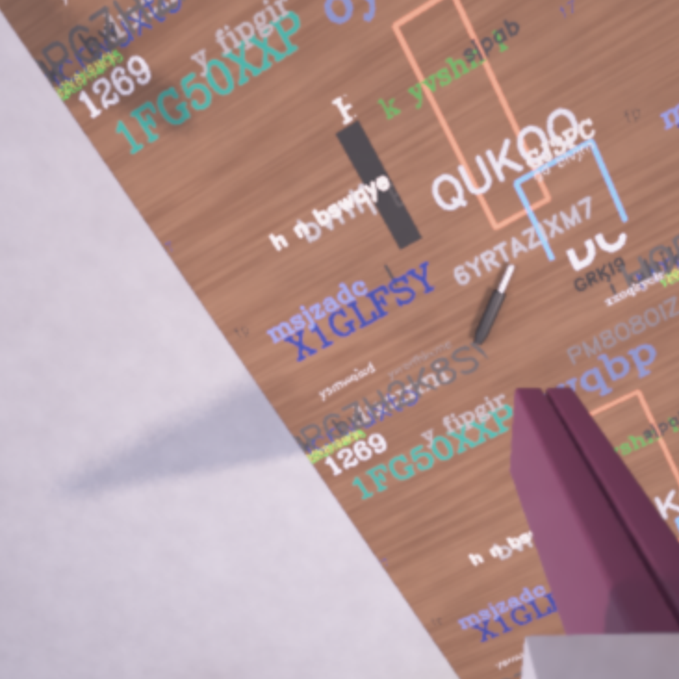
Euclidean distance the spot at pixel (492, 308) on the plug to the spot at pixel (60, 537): 161 centimeters
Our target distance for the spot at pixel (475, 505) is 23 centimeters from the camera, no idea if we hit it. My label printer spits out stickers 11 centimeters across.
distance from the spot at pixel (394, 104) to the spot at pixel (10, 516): 167 centimeters
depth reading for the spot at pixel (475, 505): 39 centimeters
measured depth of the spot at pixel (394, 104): 32 centimeters
